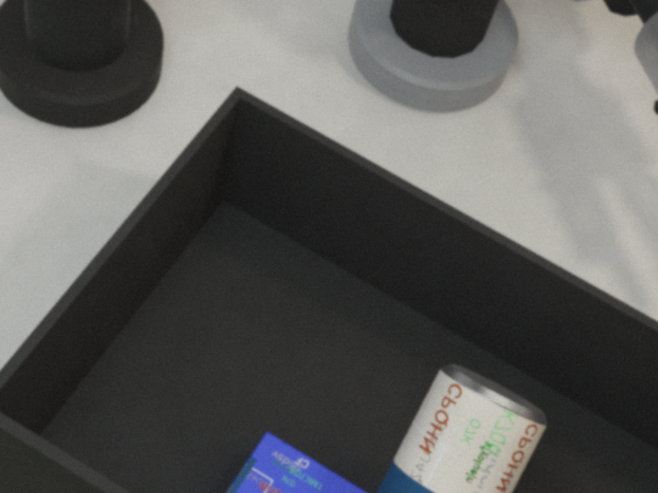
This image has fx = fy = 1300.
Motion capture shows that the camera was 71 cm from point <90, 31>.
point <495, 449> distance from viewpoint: 57.1 cm
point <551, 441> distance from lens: 69.4 cm
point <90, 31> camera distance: 71 cm
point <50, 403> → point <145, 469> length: 5.7 cm
